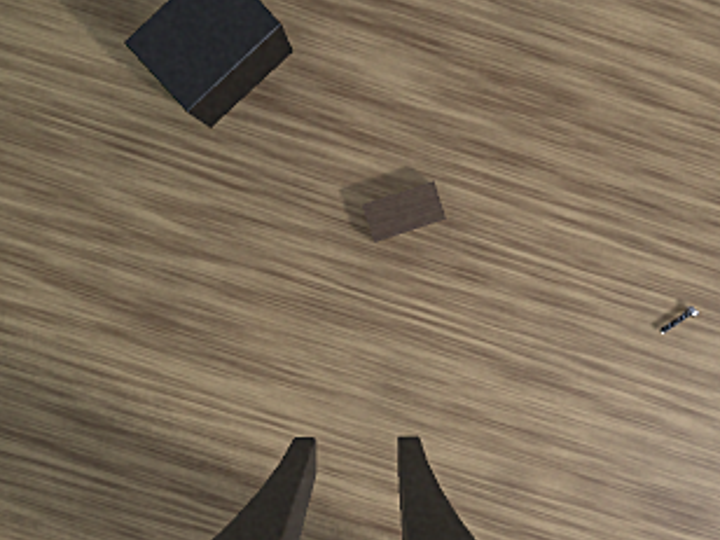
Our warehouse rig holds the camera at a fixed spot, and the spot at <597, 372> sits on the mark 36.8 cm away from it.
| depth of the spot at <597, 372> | 36.8 cm |
